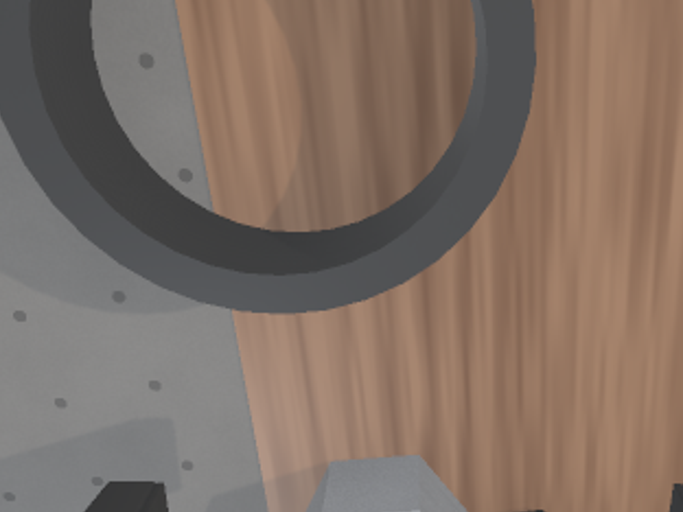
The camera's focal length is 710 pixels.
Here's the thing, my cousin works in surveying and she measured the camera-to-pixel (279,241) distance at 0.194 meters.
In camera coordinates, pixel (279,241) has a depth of 0.194 meters.
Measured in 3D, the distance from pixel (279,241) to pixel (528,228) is 0.069 meters.
